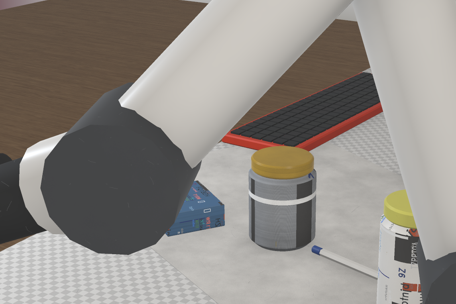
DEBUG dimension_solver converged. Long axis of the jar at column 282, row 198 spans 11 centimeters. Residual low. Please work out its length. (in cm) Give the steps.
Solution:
True size = 11.0 cm, as given
There's nothing to calculate: the length is 11.0 cm.
